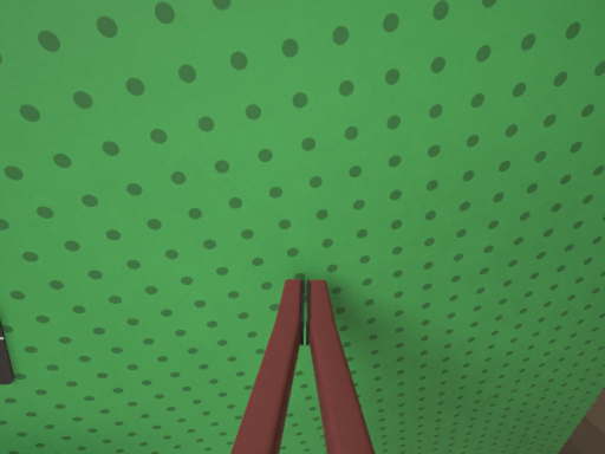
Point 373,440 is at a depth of 22.3 cm.
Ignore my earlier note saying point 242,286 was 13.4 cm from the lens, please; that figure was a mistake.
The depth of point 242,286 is 12.2 cm.
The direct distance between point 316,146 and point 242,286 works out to 5.6 cm.
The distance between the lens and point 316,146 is 9.6 cm.
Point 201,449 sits 18.8 cm from the camera.
